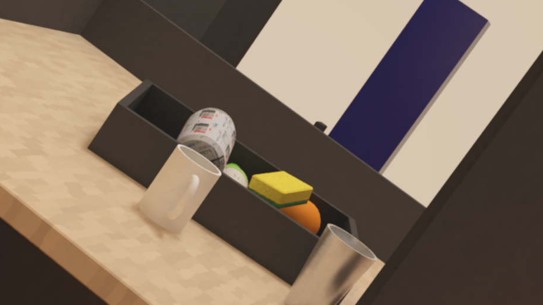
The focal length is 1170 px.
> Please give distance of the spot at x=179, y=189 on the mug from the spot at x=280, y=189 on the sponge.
26 centimeters.
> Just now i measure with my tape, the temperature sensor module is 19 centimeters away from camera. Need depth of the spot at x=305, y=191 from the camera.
171 centimeters.
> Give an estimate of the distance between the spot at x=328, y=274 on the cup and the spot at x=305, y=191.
28 centimeters.
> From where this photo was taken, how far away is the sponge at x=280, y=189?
167 centimeters.
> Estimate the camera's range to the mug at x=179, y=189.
144 centimeters.
